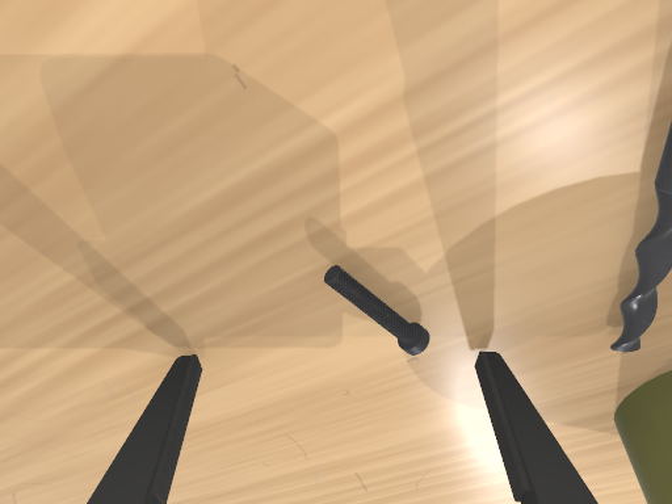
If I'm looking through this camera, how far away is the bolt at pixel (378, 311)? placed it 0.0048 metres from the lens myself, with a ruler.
About 0.097 metres, going by the photo. Is 0.0048 metres a typo?
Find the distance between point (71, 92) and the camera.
about 0.071 metres
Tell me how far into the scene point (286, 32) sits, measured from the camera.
about 0.065 metres
